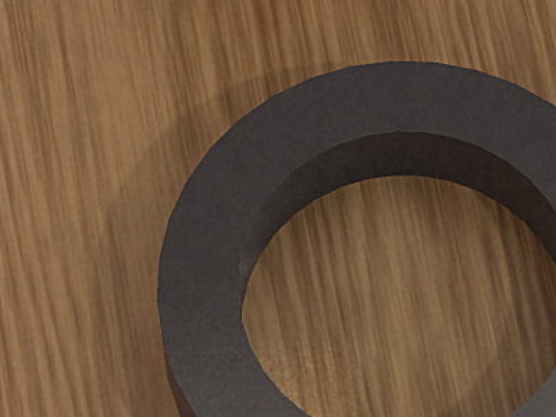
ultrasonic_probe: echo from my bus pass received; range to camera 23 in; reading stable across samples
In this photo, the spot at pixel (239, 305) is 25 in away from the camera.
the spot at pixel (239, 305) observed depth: 25 in
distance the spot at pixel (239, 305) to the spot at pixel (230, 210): 0.7 in
